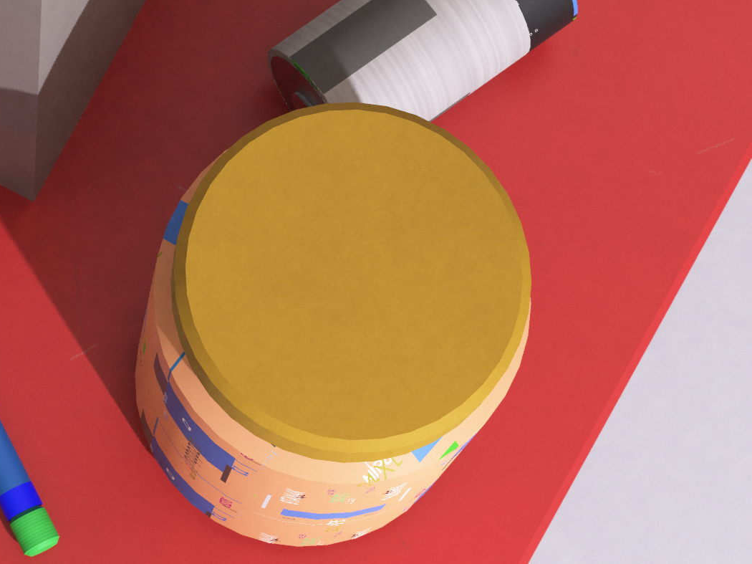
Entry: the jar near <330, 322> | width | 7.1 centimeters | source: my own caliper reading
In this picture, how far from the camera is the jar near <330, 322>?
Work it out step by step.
Physical span ≈ 7.1 cm, as given
Opposite edges: (175, 209), (475, 434)
Span in pixels = √((475 − 175)² + (434 − 209)²) = 375 px
Focal length ≈ 3130 px
Distance from the camera = focal length × physical span / span in pixels = 3130 × 7.1 / 375 = 59.3 cm
